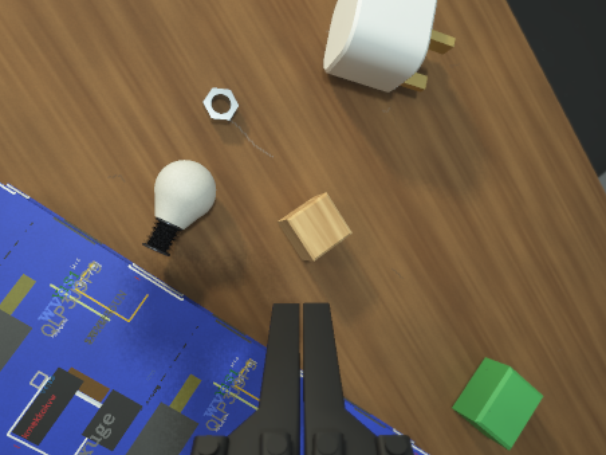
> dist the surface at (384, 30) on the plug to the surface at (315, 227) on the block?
Approximately 8.1 cm.
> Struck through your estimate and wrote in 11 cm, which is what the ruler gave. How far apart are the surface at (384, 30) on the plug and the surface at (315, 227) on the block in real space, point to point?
11 cm.
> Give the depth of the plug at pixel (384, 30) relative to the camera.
Approximately 24 cm.
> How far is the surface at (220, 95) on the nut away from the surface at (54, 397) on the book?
Approximately 18.1 cm.
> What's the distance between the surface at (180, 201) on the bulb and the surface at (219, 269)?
Approximately 5.2 cm.
